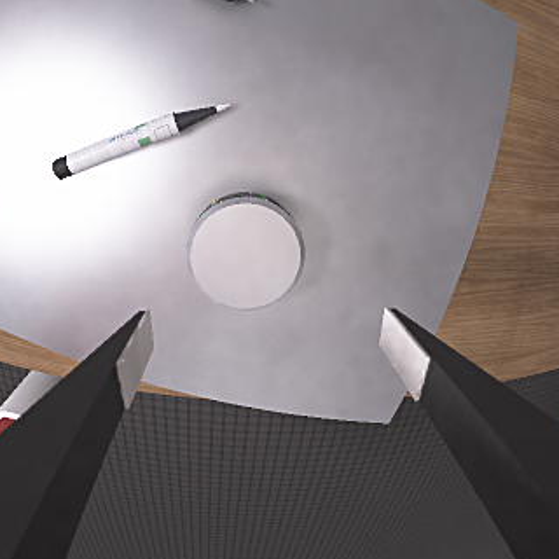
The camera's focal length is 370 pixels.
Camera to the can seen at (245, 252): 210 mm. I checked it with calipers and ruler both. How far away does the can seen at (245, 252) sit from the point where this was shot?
It's 210 mm.
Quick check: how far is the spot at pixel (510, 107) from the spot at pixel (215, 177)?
Straight line: 234 mm.
